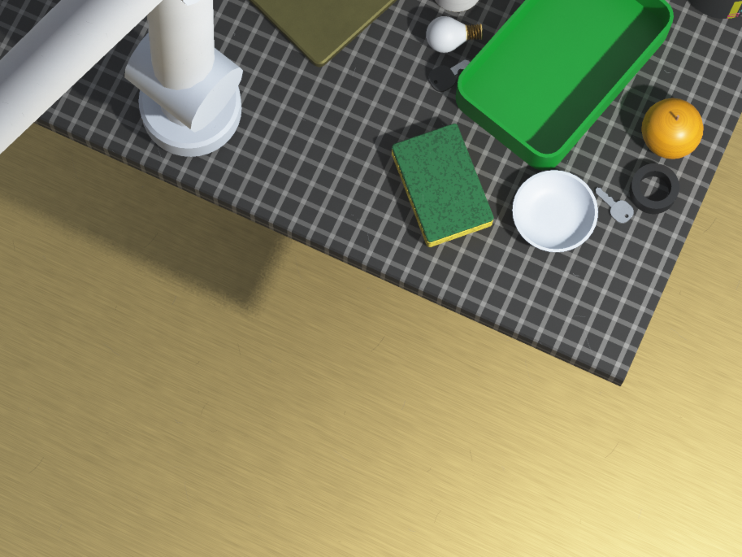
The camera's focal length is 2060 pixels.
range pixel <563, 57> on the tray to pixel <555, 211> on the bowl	0.17 metres
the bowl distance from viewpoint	2.09 metres
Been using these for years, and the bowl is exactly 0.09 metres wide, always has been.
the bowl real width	0.09 metres
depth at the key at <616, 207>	2.22 metres
